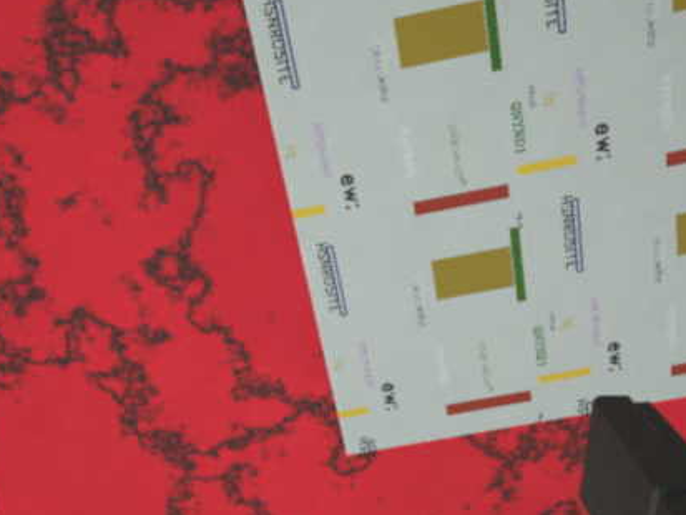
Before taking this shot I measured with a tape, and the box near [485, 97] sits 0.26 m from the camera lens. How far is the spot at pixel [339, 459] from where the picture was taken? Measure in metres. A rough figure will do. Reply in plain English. The distance between the lens and the spot at pixel [339, 459] is 0.39 m.
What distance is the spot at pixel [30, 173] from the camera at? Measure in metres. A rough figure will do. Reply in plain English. The distance between the lens and the spot at pixel [30, 173] is 0.31 m.
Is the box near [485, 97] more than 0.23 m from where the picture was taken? yes
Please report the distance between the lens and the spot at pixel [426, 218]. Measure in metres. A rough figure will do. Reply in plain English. Relative to the camera, the spot at pixel [426, 218] sits at a depth of 0.28 m.
